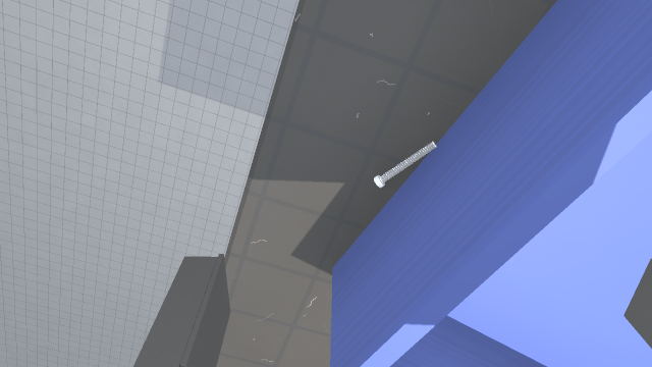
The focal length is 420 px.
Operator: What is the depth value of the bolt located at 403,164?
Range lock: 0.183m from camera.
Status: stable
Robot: 0.183m.
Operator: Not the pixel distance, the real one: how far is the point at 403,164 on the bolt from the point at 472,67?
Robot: 0.048m.
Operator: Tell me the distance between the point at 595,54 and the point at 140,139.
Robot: 1.366m.
